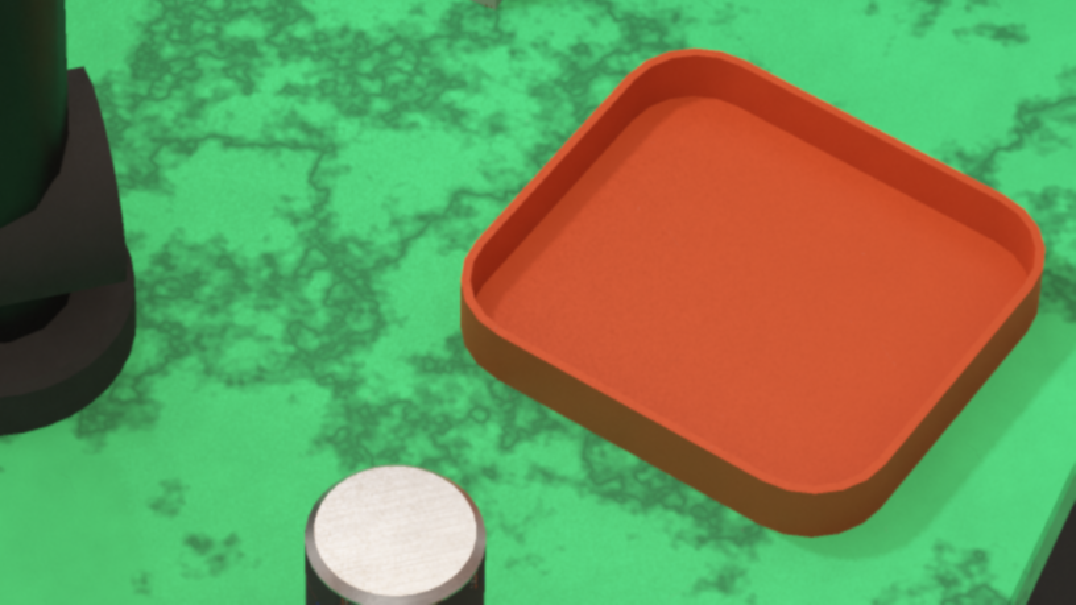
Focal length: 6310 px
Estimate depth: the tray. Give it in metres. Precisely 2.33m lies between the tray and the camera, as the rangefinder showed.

That's 2.33m.

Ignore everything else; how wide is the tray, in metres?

0.18m

